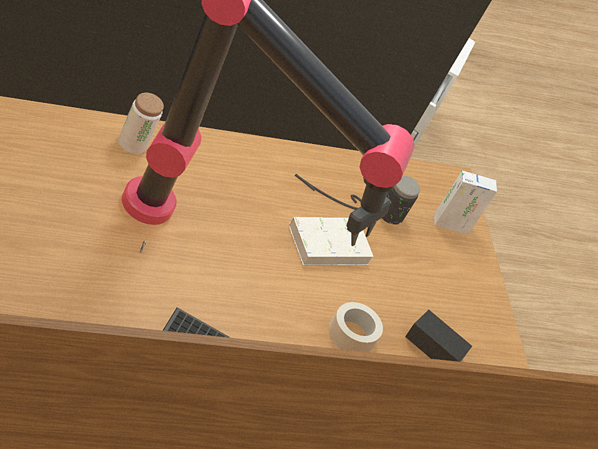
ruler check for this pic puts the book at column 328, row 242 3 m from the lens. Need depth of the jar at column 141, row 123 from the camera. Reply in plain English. That's 2.94 m.
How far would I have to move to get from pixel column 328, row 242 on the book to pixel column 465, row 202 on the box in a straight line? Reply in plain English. 0.29 m
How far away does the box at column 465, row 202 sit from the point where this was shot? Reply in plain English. 3.12 m from the camera.
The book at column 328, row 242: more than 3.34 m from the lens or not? No
